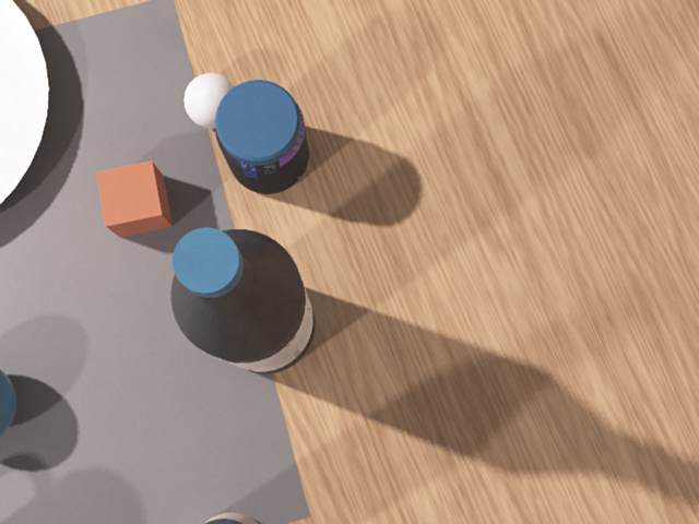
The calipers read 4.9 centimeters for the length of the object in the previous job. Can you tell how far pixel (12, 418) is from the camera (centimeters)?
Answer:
About 67.2 cm
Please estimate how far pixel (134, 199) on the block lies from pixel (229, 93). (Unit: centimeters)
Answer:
About 11.2 cm
